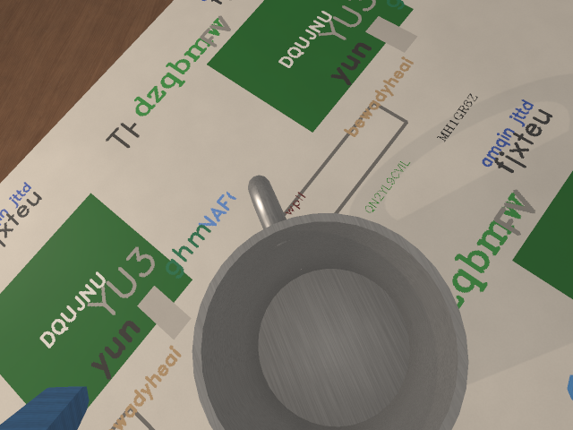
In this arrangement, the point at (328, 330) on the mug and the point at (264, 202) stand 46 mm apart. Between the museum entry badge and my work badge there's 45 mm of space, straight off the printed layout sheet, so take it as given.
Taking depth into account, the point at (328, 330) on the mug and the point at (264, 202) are 46 mm apart.
